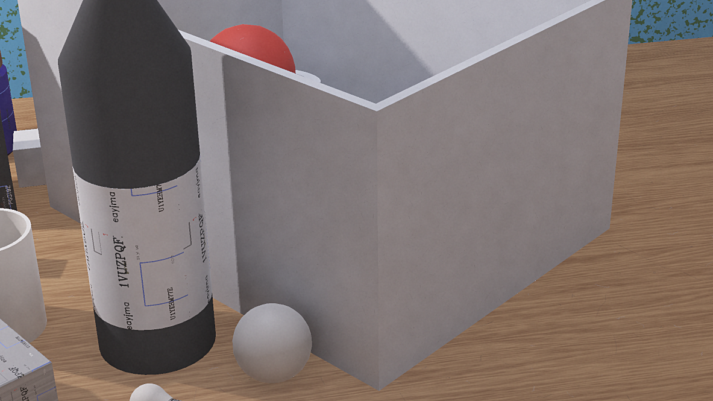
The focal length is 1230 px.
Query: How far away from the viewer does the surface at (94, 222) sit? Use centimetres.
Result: 84.4 cm.
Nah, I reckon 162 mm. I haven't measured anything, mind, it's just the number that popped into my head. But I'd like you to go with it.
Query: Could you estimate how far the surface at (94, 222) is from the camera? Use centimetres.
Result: 84.4 cm.
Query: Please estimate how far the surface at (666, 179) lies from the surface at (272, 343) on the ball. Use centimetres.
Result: 46.6 cm.
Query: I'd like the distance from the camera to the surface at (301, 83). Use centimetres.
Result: 80.8 cm.
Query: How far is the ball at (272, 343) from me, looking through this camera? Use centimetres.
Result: 85.2 cm.
